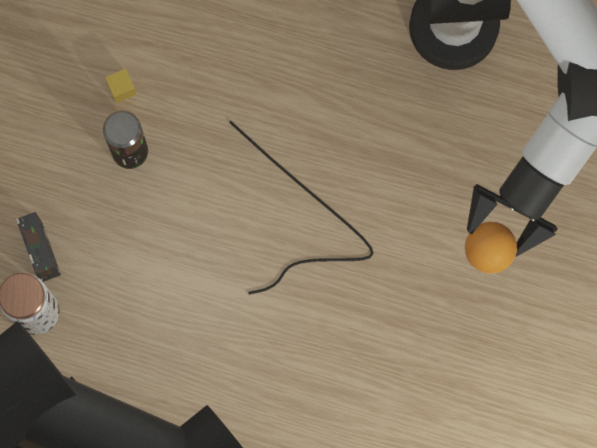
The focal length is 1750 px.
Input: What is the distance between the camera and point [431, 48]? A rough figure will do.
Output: 2.5 m
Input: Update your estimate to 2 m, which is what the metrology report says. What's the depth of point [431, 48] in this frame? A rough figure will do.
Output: 2 m
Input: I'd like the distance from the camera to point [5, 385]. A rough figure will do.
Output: 1.5 m
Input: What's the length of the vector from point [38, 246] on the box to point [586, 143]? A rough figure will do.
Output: 0.6 m
